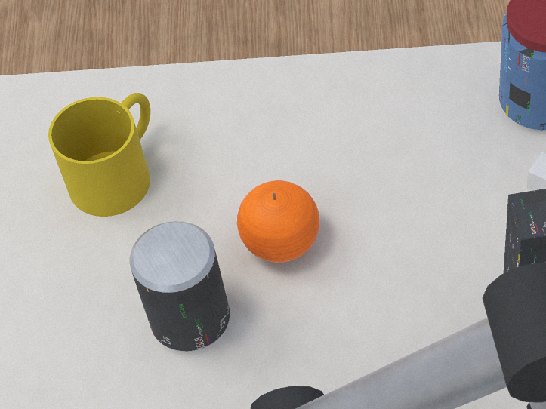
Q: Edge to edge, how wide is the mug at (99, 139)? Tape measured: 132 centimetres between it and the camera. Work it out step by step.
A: Depth = 132.0 cm (given)
Endpoints: (57, 161), (143, 152)
Size in pixels = √((143 - 57)² + (161 - 152)²) = 86 px
Focal length ≈ 1400 px
Actual size = depth · size in pixels / focal length = 132.0 · 86 / 1400 = 8.1 cm
